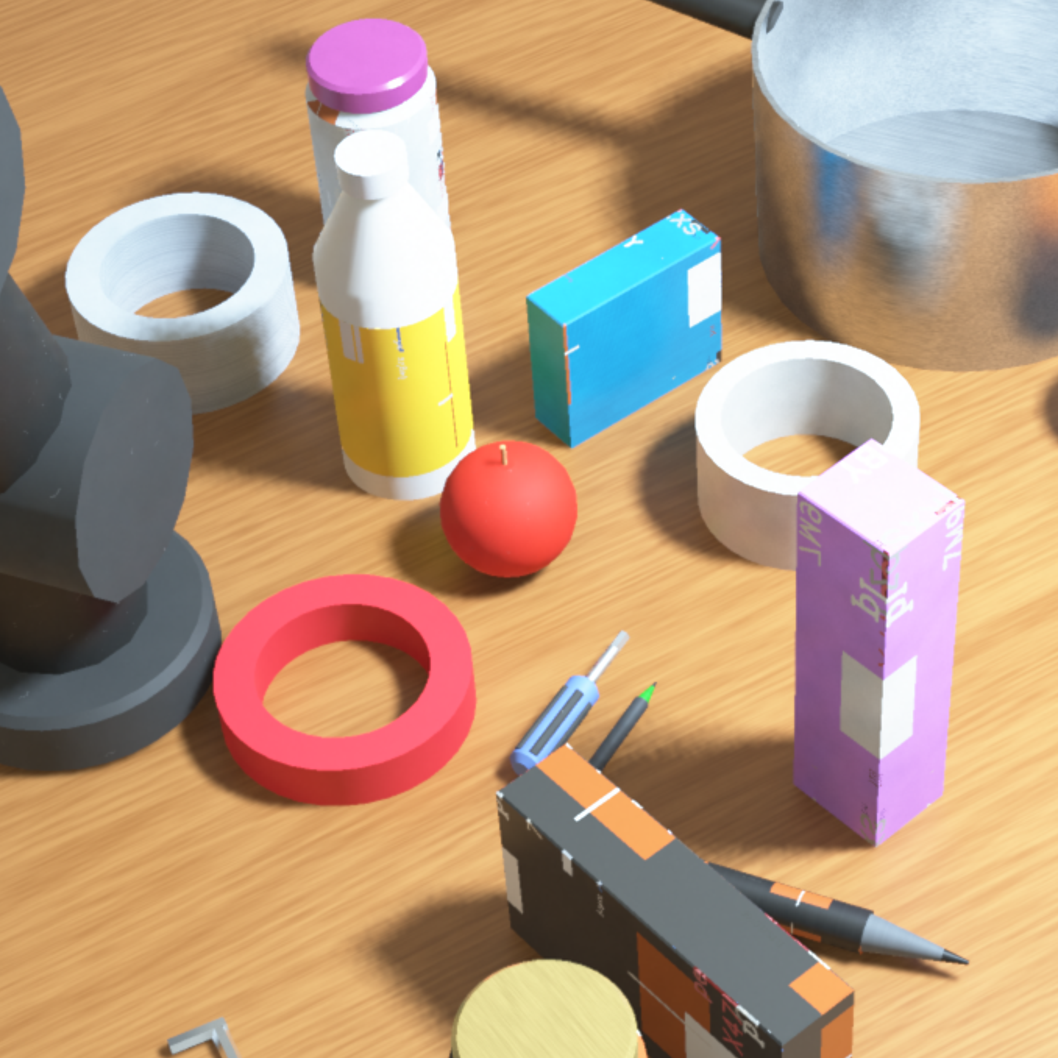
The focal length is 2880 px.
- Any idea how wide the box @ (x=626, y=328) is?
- around 0.1 metres
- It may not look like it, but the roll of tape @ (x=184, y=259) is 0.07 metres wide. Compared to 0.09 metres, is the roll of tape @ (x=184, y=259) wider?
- no
